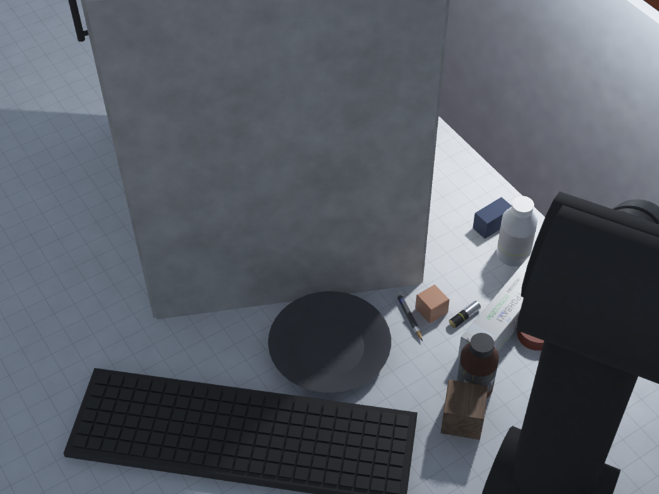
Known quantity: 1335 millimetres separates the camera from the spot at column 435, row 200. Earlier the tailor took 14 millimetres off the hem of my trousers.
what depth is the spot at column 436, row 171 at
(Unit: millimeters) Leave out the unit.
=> 1367
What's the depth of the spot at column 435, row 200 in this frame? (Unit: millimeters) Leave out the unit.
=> 1335
